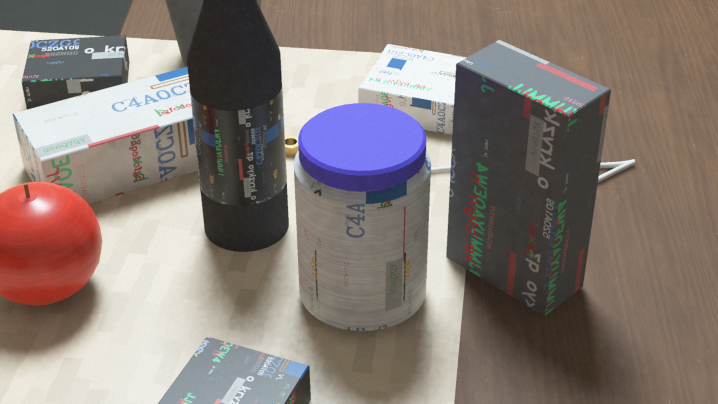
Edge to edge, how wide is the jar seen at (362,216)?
8 cm
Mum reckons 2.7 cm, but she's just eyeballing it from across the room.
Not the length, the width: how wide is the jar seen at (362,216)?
8 cm
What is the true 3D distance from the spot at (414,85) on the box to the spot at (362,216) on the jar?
27 cm
